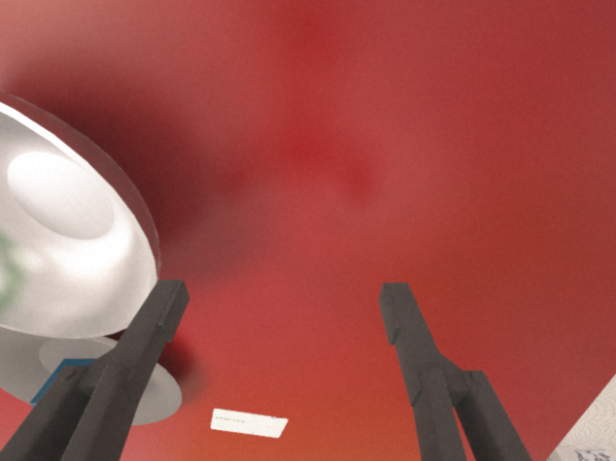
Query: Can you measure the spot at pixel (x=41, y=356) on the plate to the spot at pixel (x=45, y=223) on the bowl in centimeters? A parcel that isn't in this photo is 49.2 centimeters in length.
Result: 16.6 centimeters or so.
